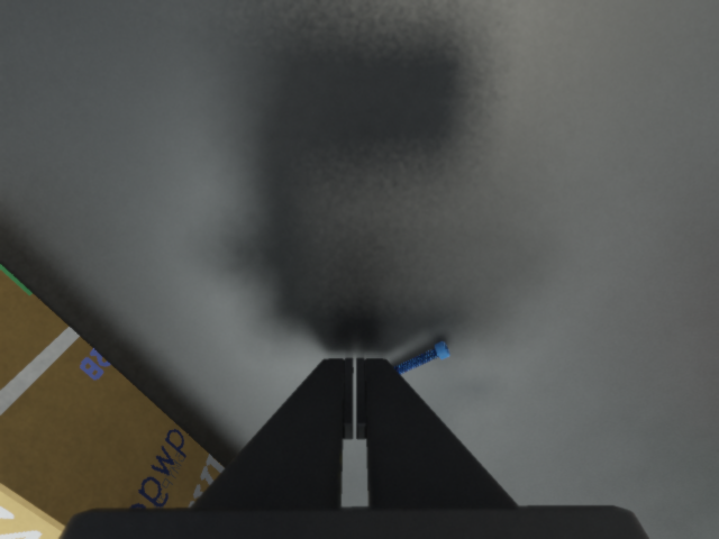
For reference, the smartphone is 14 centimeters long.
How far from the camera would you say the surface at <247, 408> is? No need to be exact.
The surface at <247, 408> sits about 14 centimeters away.
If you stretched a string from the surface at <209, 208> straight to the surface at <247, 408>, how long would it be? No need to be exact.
Close to 7 centimeters.
